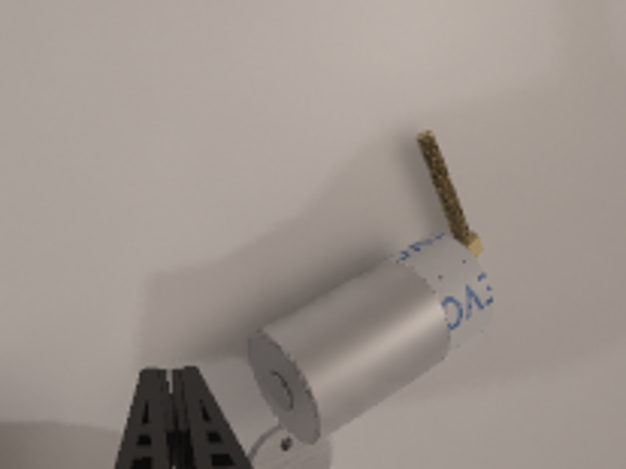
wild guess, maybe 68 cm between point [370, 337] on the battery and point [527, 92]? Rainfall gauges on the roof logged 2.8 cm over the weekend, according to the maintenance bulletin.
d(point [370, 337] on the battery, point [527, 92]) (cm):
11.9
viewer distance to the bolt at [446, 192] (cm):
22
